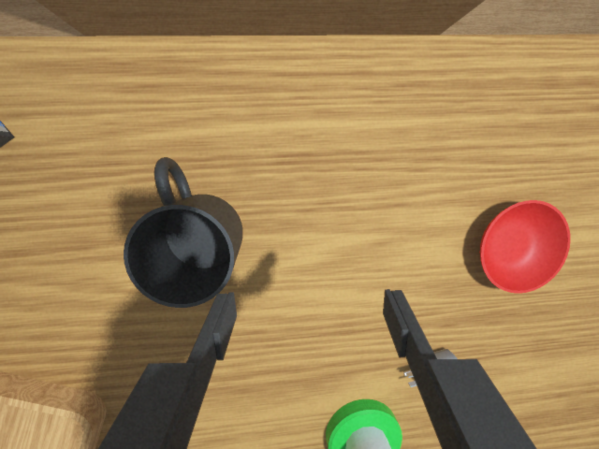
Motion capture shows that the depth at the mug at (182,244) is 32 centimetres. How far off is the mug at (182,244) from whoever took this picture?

32 centimetres.

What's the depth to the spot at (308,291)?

35 centimetres.

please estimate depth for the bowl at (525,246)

36 centimetres.

